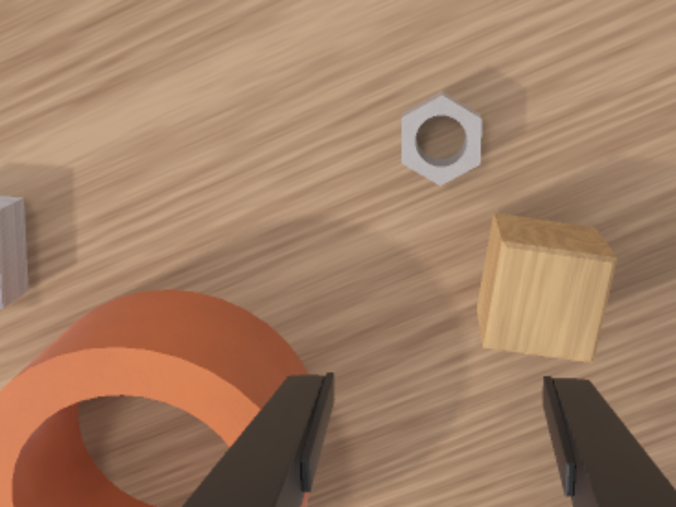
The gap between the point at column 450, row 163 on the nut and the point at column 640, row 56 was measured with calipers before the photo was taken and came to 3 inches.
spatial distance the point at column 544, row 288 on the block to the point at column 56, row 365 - 6.2 inches.
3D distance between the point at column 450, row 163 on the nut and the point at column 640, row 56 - 3 inches.
